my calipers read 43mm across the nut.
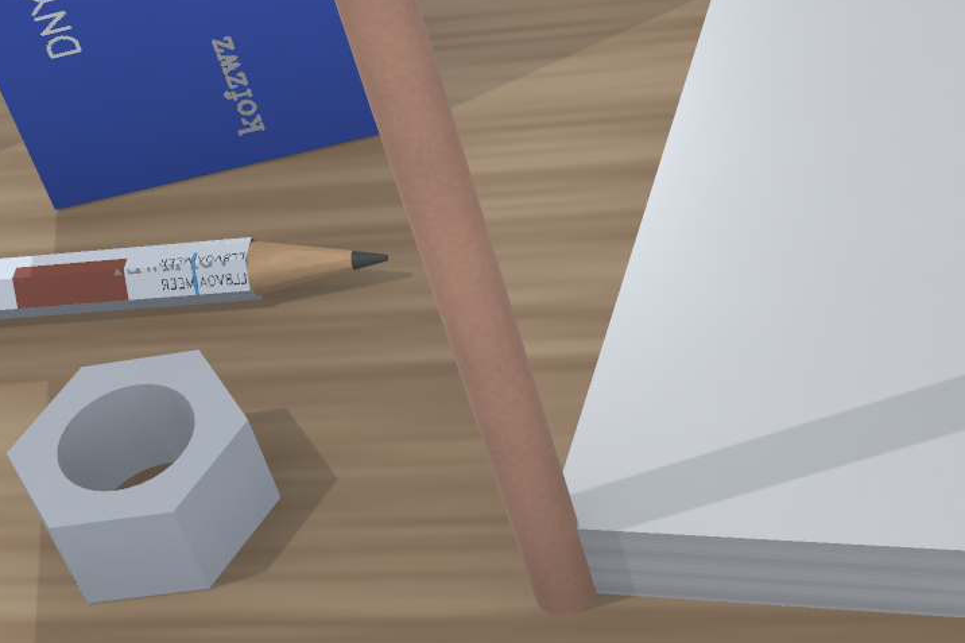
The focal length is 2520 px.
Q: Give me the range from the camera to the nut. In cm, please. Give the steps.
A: Real span = 4.3 cm (given)
Opposite edges: (48, 529), (248, 421)
Span in the image = √((248 - 48)² + (529 - 421)²) = 227 px
Depth = focal length × real span / span in the image = 2520 × 4.3 / 227 = 47.7 cm
